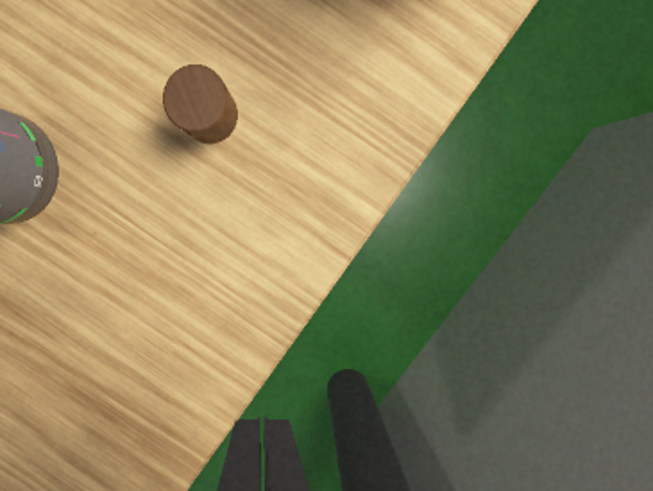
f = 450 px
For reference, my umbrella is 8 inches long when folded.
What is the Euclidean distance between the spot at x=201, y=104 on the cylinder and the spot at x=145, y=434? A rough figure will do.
about 7 inches
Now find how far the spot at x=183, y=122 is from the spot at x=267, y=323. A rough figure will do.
about 4 inches
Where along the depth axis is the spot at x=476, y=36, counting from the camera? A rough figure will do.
about 9 inches
